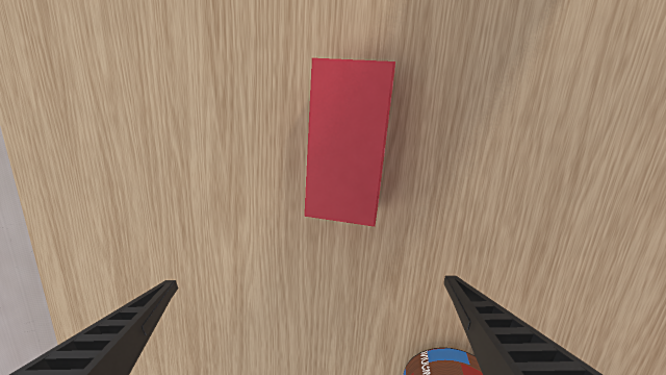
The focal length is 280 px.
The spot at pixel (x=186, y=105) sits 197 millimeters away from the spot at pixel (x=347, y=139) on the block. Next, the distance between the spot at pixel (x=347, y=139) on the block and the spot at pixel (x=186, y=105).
197 millimeters
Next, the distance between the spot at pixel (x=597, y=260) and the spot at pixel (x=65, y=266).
approximately 668 millimeters
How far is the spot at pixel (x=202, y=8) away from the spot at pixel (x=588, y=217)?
approximately 419 millimeters
